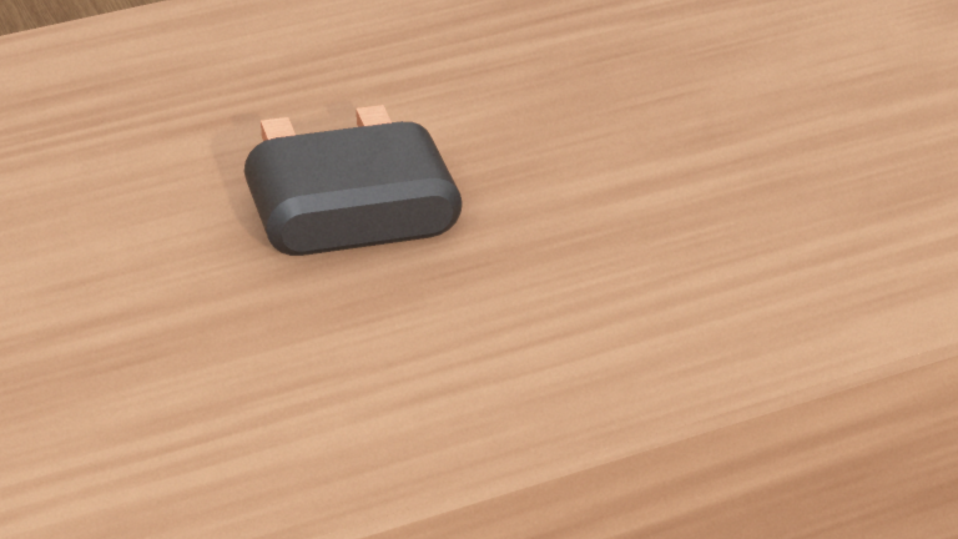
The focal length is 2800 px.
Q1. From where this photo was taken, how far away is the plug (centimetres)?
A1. 59.6 cm.

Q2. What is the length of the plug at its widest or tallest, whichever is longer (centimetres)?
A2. 4.2 cm.

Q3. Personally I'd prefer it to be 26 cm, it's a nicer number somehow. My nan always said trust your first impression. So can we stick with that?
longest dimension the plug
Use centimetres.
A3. 4.2 cm.

